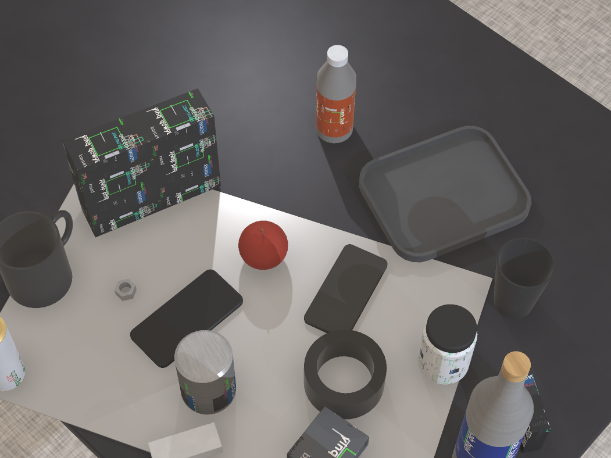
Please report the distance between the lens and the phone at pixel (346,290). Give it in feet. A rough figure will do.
6 feet
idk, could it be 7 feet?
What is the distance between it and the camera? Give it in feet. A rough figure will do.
6 feet
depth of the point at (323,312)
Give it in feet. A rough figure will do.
5 feet
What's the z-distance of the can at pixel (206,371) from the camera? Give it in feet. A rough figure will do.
5 feet
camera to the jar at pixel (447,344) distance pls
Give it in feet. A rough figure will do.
5 feet
